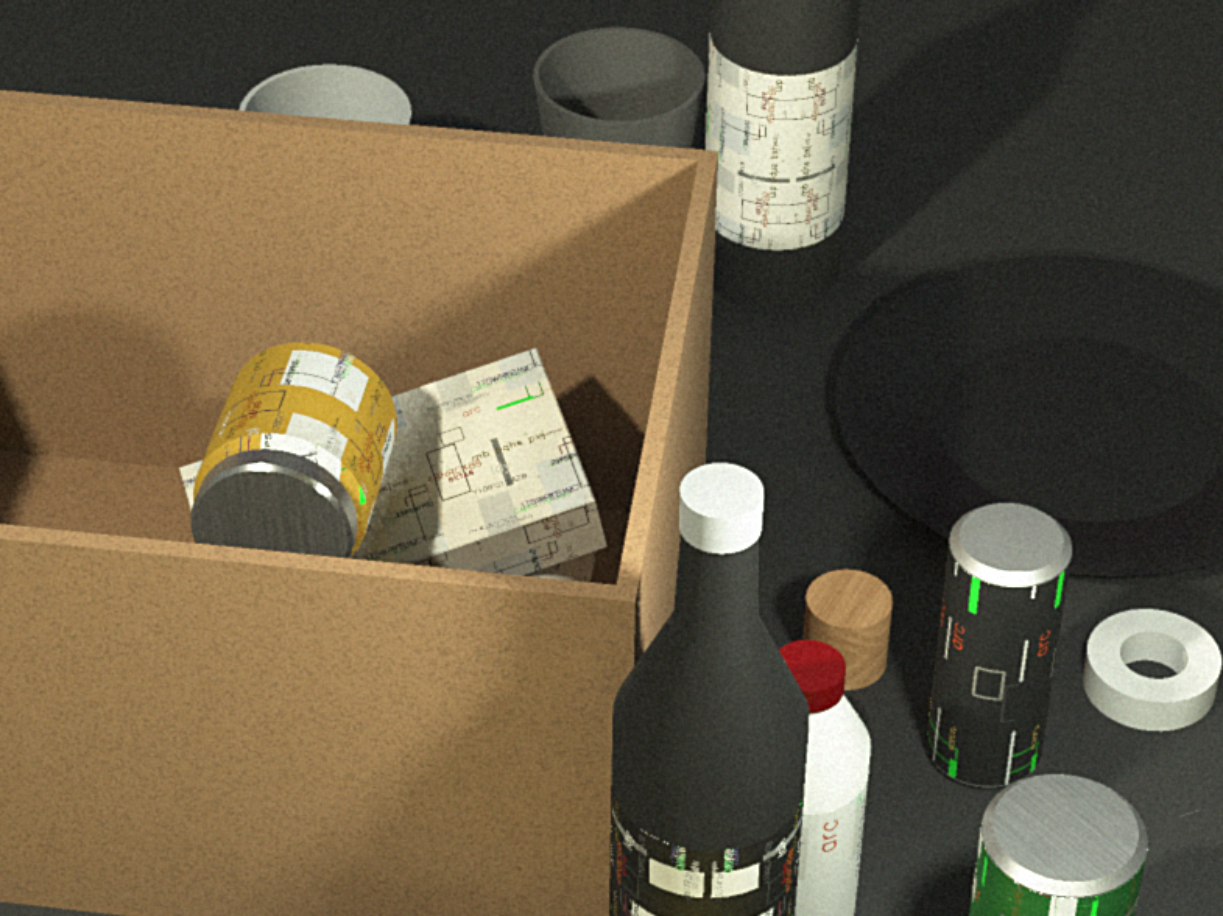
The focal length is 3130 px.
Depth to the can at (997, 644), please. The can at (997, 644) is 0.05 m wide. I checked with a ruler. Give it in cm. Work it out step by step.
Real span = 5.0 cm (from the question)
Edge pixels: (938, 636), (1056, 653)
Span in the image = √((1056 − 938)² + (653 − 636)²) = 119 px
Distance = focal length × real span / span in the image = 3130 × 5.0 / 119 = 131.5 cm
